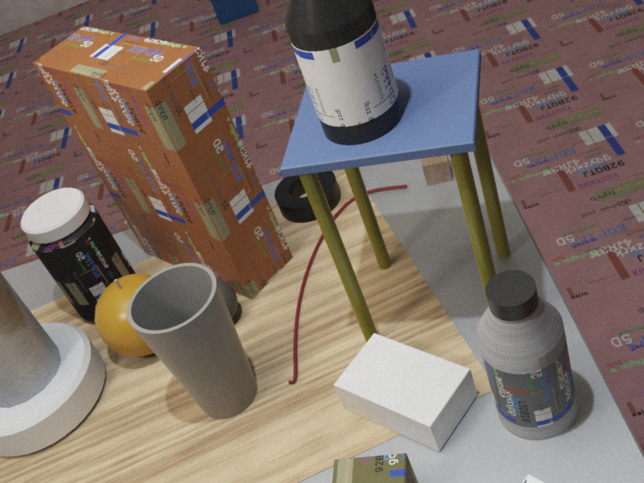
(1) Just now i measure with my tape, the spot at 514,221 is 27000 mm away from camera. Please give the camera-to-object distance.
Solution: That 27000 mm doesn't fit this picture. I'd estimate 729 mm.
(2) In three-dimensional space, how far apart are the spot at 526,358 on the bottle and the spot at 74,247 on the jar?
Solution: Somewhere around 403 mm.
